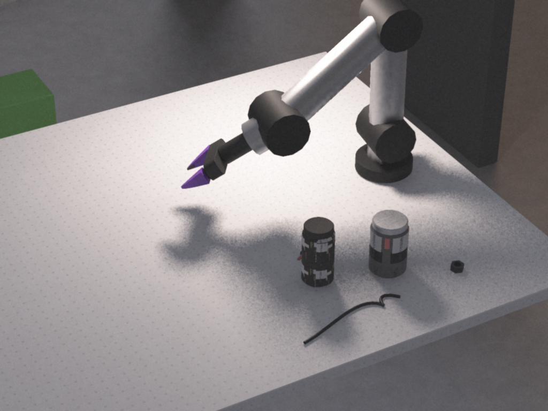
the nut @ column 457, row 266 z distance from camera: 2.98 meters
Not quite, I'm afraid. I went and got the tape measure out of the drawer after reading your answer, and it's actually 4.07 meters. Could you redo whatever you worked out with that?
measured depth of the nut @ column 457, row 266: 4.07 meters
